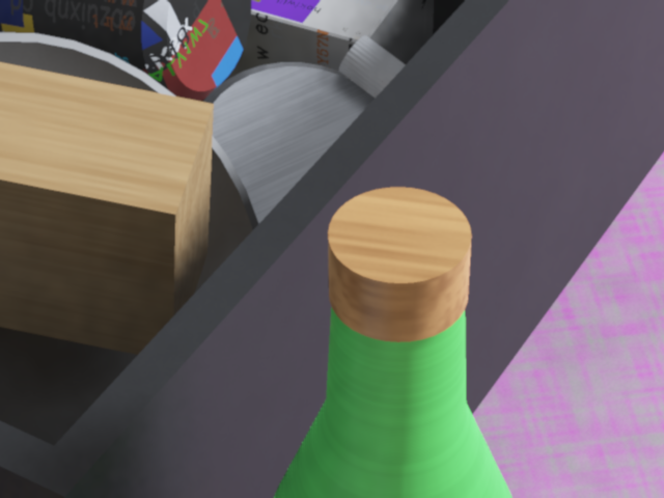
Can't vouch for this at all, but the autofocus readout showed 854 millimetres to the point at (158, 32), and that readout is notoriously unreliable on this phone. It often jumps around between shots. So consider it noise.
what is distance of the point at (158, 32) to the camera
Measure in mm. 667 mm
